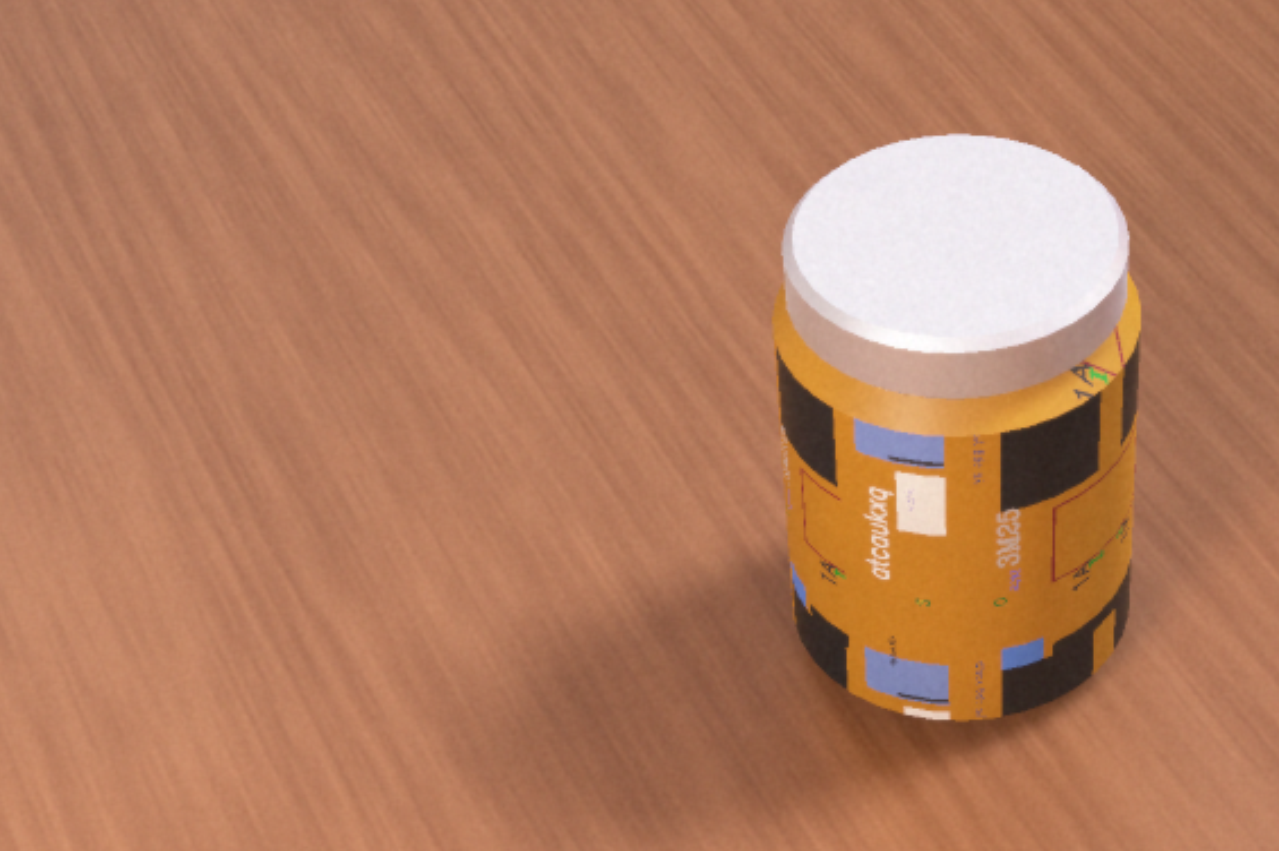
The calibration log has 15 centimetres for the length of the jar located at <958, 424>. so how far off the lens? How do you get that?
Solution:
Actual span ≈ 15.0 cm (given)
Endpoints: (956, 136), (956, 718)
Apparent span = 718 - 136 = 582 px
Focal length ≈ 3000 px
Depth = focal length × actual span / apparent span = 3000 × 15.0 / 582 = 77.3 cm
